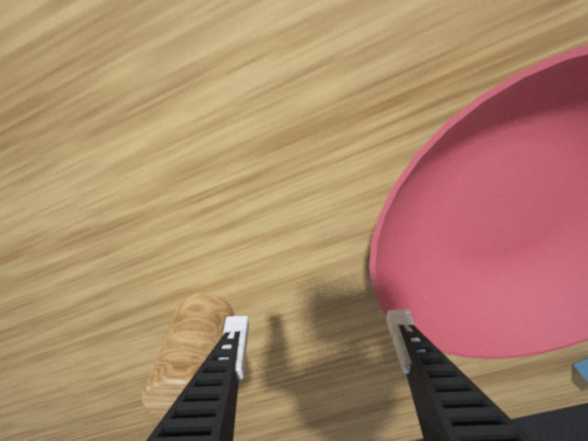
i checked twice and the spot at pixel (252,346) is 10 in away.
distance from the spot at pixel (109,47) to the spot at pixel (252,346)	8 in.
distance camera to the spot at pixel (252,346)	10 in.
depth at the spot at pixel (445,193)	7 in.
